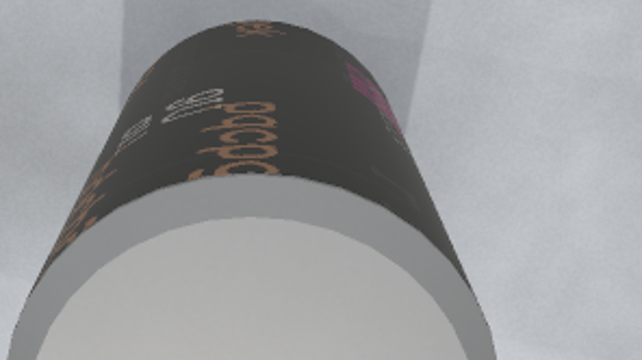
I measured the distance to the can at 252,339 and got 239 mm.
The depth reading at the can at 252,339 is 239 mm.
